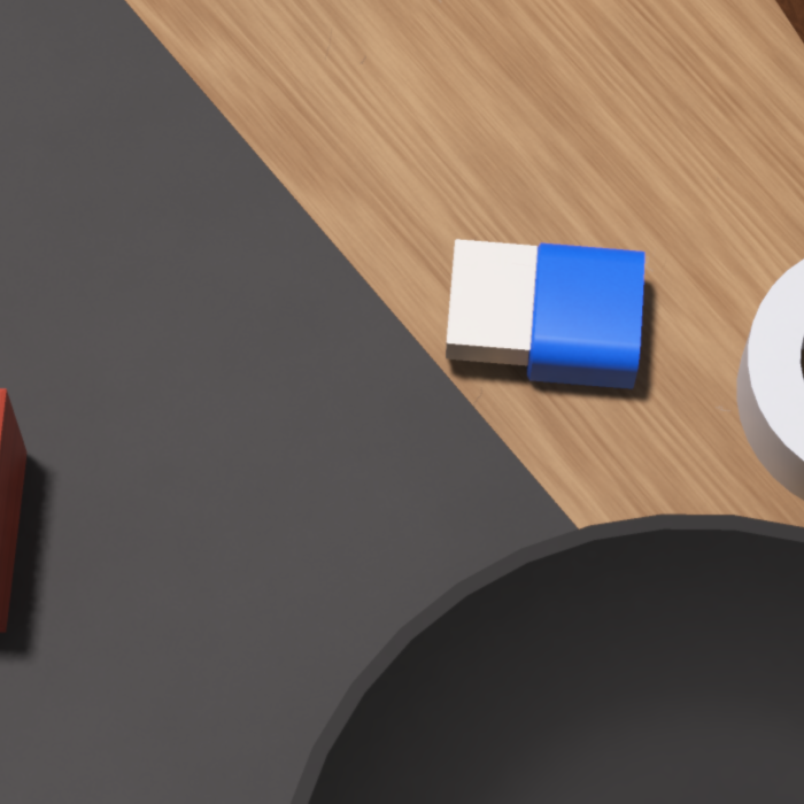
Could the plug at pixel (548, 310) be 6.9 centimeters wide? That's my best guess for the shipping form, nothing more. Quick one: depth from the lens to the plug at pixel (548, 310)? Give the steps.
True size ~ 3.8 cm
Opposite edges: (449, 304), (641, 320)
Size in the image = sqrt((641 - 449)**2 + (320 - 304)**2) = 193 px
Focal length ~ 2830 px
Distance from the camera = focal length * true size / size in the image = 2830 * 3.8 / 193 = 55.7 cm
